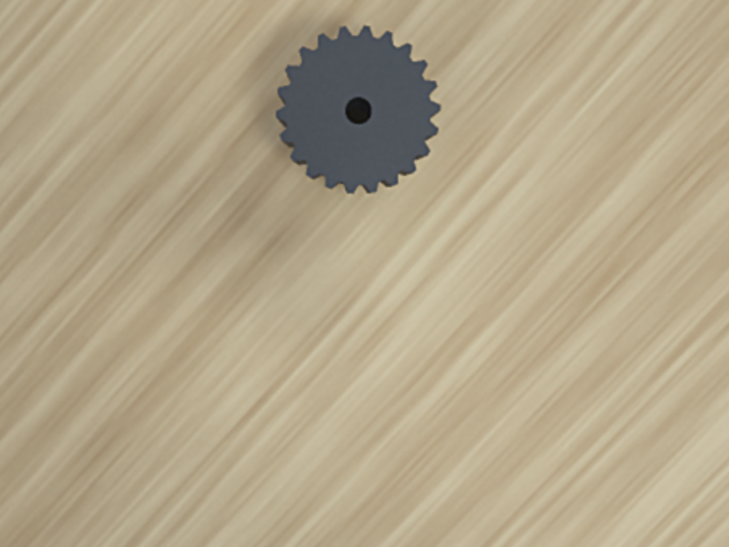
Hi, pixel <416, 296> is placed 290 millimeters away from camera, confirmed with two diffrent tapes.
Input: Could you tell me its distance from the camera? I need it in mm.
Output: 290 millimeters.
